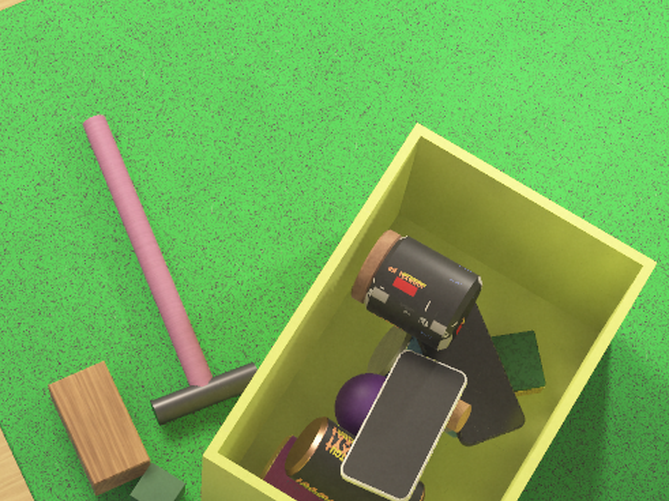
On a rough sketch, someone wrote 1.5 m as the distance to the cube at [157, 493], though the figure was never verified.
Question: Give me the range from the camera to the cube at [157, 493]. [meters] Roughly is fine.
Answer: 2.1

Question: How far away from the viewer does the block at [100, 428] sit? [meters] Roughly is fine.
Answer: 2.1

